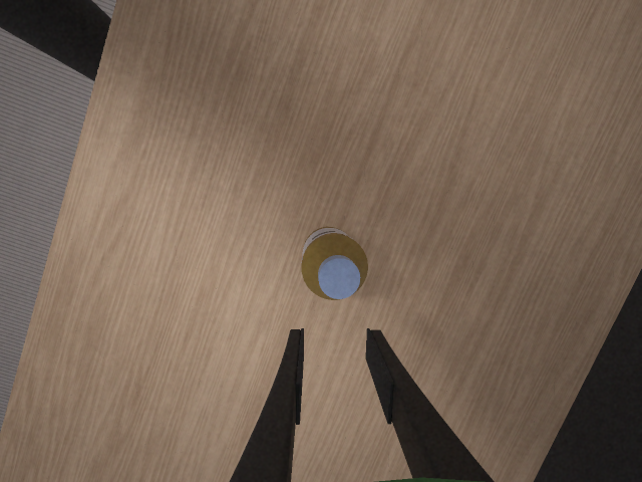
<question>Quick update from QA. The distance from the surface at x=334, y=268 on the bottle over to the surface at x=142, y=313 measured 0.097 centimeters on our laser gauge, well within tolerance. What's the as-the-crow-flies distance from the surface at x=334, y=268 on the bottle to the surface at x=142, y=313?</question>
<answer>Roughly 24.6 centimeters. The 0.097 centimeters figure must have the wrong number or unit.</answer>
